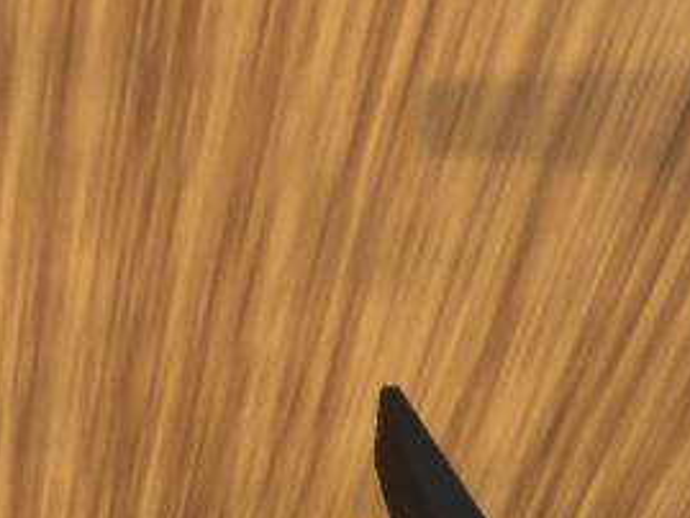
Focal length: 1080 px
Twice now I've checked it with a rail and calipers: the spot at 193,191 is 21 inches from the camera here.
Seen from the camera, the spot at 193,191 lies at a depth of 21 inches.
